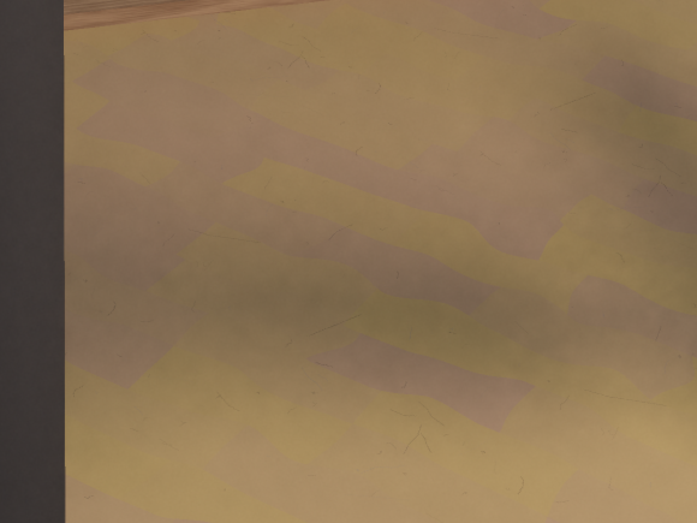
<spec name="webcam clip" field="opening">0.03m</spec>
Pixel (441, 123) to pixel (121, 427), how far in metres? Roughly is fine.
0.34m.

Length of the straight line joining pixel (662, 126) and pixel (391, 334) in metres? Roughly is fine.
0.27m.

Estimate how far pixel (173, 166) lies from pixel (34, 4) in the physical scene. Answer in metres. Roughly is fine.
0.78m.

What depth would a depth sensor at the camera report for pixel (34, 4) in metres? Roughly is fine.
0.55m.

